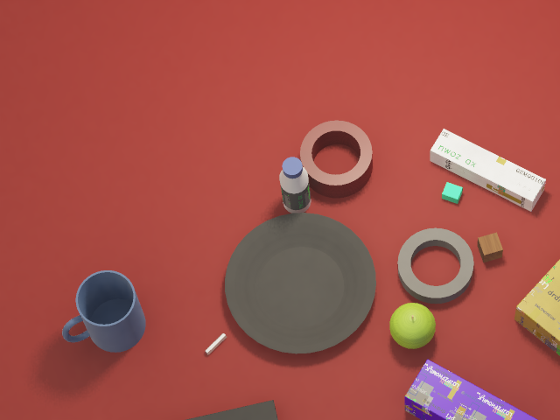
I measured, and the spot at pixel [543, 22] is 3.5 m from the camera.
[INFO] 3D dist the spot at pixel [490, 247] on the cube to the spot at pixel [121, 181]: 0.7 m
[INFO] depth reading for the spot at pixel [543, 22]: 3.5 m
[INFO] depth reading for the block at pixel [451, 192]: 3.3 m
